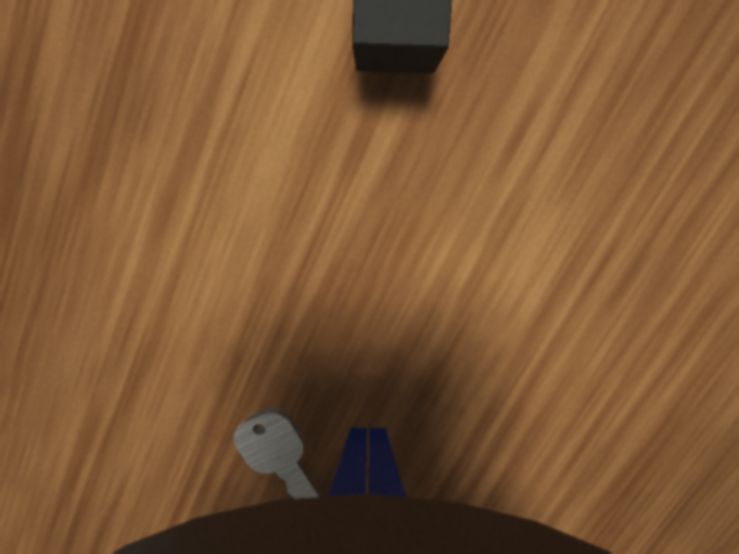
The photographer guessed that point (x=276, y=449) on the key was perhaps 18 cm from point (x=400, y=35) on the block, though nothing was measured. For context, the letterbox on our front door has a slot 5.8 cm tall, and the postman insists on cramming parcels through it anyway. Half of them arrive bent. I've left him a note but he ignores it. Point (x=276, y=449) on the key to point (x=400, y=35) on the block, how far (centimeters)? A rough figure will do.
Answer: 12 cm
